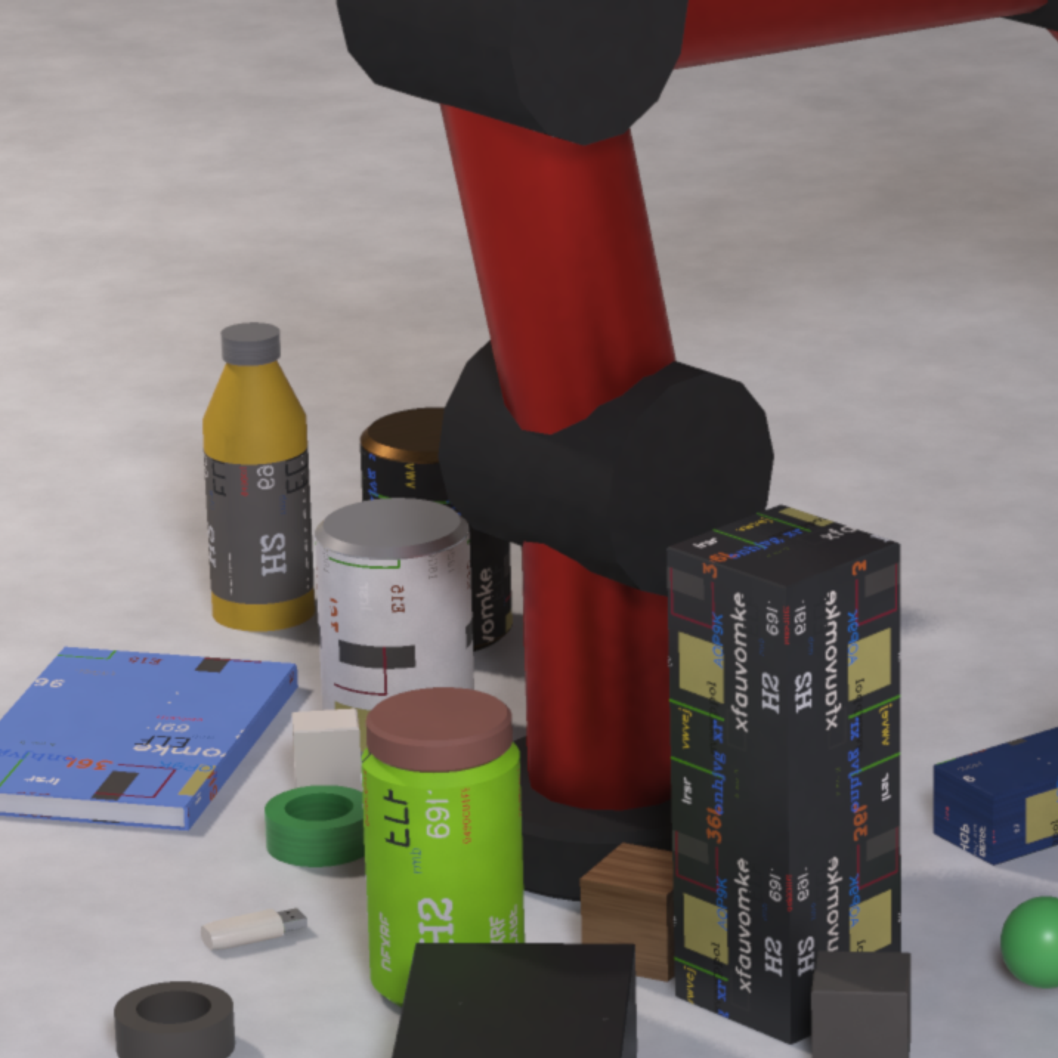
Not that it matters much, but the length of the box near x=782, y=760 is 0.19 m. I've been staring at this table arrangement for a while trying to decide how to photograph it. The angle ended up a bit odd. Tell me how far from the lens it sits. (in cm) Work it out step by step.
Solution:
Actual size: about 19.0 cm (as stated)
Endpoints: (782, 506), (788, 1043)
Apparent size = sqrt((788 - 782)^2 + (1043 - 506)^2) = 537 px
Focal length: about 5290 px
Depth = focal length * actual size / apparent size = 5290 * 19.0 / 537 = 187.2 cm
